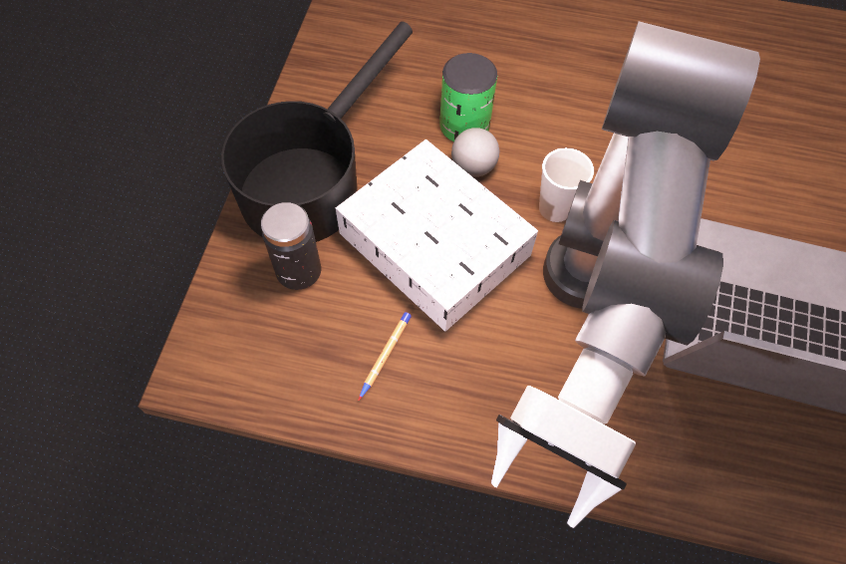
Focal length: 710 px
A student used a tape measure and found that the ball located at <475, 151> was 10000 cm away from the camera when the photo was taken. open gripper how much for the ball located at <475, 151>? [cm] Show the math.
10000 cm can't be right, so I'll go by the picture.
Distance ≈ 96.1 cm
Edges: (457, 135), (495, 166)
Span in pixels = √((495 - 457)² + (166 - 135)²) = 49 px
Physical span = distance × span in pixels / focal length = 96.1 × 49 / 710 = 6.6 cm
